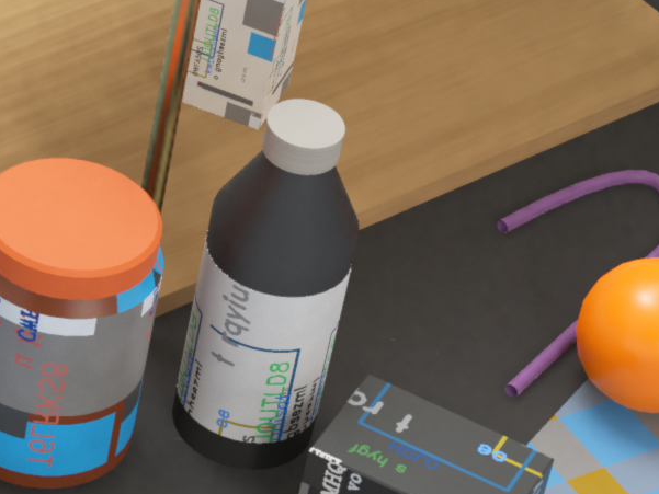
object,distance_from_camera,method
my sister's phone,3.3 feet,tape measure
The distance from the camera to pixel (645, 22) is 5.5 feet.
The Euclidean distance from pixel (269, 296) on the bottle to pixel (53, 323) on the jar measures 0.3 feet.
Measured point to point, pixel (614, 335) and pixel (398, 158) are 0.5 feet apart.
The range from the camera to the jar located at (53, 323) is 4.3 feet.
